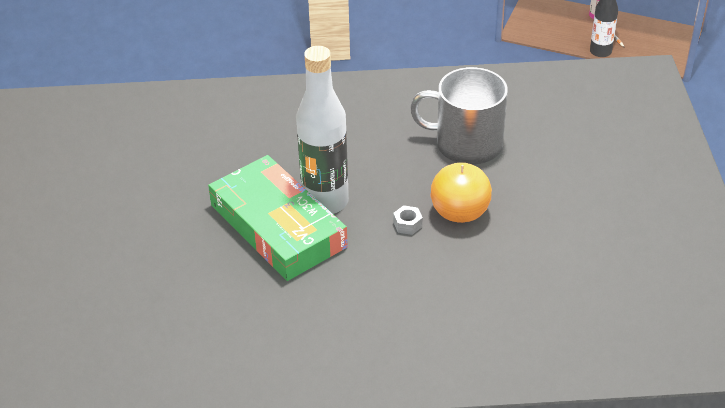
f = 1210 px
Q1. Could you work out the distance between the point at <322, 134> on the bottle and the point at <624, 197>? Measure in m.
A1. roughly 0.4 meters

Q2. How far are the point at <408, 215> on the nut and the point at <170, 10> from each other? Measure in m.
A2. Approximately 2.15 meters.

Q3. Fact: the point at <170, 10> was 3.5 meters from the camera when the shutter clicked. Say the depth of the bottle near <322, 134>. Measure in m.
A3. The depth is 1.44 meters.

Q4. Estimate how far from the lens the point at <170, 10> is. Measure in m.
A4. It's 3.5 meters.

